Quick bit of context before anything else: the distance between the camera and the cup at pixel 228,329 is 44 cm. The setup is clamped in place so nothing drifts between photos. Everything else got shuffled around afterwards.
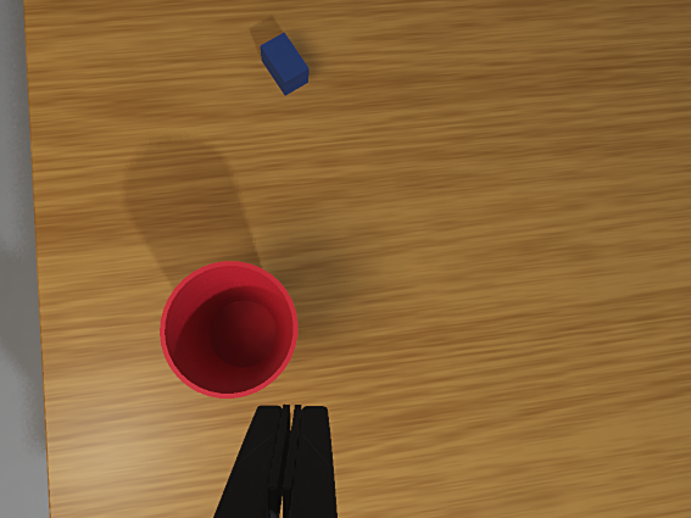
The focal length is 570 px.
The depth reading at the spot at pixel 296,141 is 47 cm.
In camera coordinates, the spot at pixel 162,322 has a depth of 34 cm.
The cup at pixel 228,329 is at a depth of 44 cm.
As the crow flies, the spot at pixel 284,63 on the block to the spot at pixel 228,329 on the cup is 22 cm.
